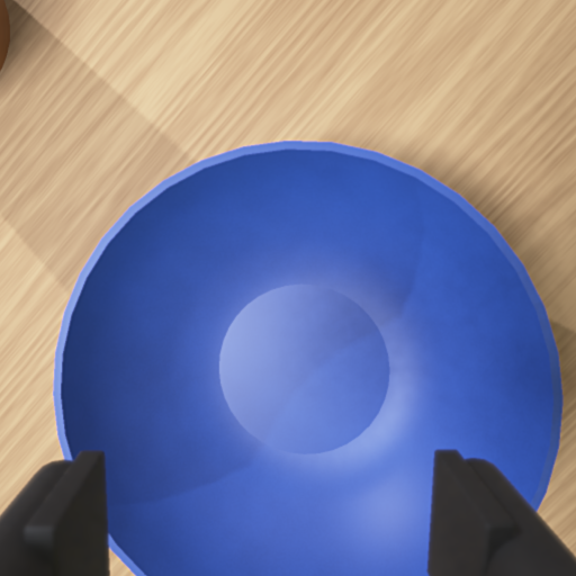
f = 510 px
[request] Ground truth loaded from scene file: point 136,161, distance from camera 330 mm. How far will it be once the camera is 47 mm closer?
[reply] 283 mm.
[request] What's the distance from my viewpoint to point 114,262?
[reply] 269 mm.
